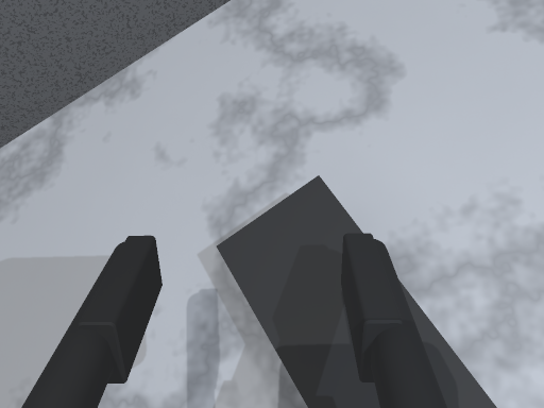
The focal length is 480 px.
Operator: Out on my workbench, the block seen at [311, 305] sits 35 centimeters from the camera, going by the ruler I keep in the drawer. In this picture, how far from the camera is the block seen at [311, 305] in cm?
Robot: 35 centimeters
